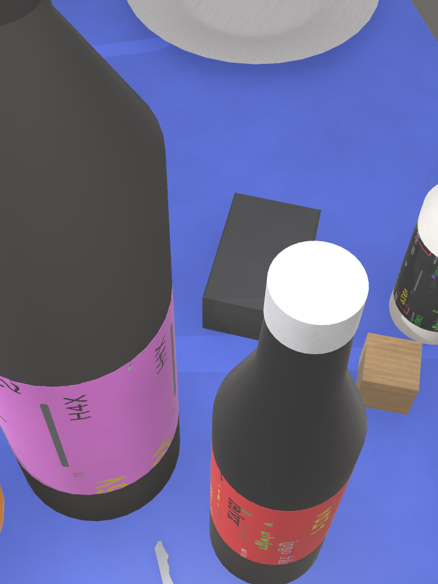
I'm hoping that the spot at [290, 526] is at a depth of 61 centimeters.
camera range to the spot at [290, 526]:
34.3 centimeters
